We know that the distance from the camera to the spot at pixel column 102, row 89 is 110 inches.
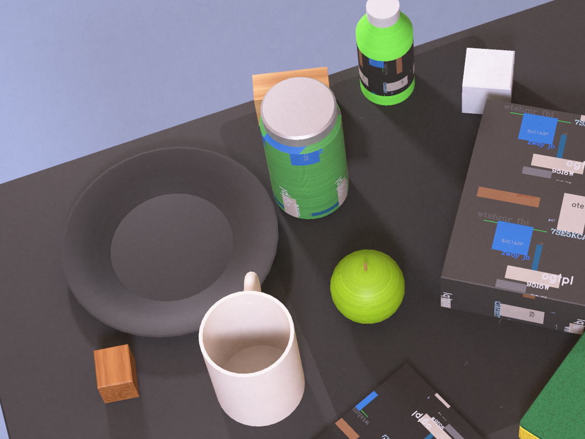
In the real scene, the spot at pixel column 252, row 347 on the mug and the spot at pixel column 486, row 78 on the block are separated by 14.5 inches, point to point.
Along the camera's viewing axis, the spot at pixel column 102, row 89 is 110 inches out.
